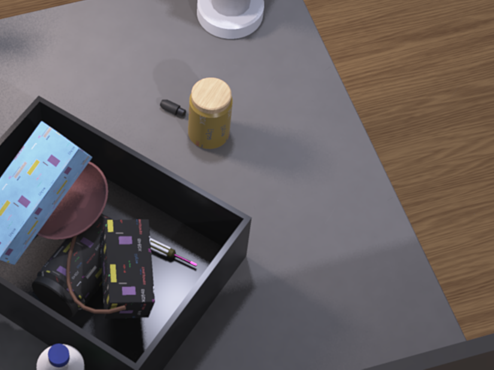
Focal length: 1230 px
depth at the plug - 2.07m
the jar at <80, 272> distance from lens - 1.83m
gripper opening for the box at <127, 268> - 0.07m
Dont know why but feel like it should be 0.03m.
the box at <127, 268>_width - 0.07m
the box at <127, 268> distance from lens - 1.76m
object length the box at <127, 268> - 0.14m
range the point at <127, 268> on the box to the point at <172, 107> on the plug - 0.4m
